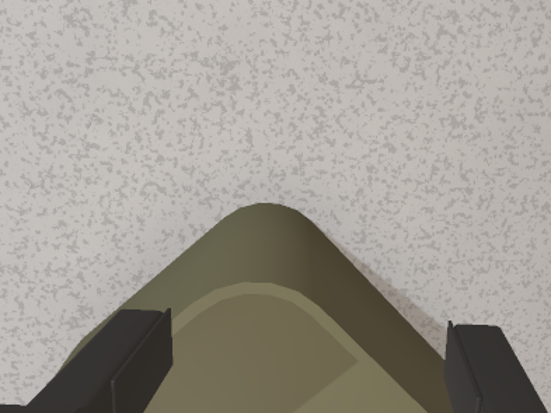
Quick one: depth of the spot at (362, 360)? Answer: 19 cm
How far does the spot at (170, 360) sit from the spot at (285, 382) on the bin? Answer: 16 cm
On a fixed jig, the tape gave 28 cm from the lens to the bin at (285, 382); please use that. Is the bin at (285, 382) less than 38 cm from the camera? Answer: yes
